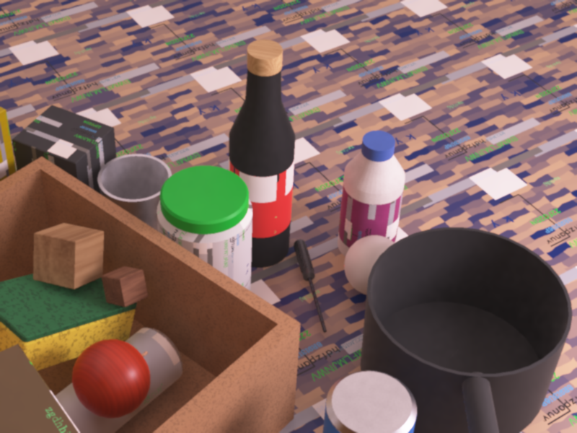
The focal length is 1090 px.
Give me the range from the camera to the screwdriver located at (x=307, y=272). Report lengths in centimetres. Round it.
The depth is 104 cm.
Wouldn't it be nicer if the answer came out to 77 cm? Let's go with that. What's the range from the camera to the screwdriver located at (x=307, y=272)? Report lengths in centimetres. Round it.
The depth is 104 cm.
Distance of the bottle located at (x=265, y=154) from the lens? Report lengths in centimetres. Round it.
96 cm, roughly.
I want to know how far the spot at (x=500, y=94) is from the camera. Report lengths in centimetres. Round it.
Depth: 128 cm.
